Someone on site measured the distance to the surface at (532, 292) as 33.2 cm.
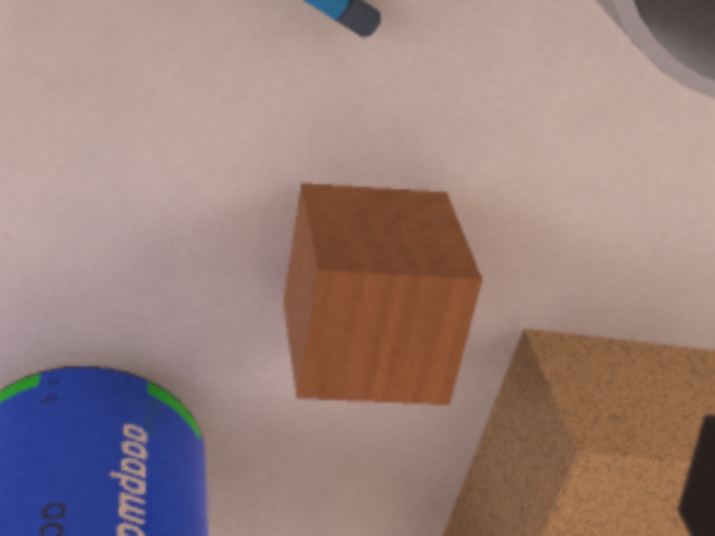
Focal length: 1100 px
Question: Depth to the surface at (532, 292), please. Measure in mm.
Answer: 332 millimeters

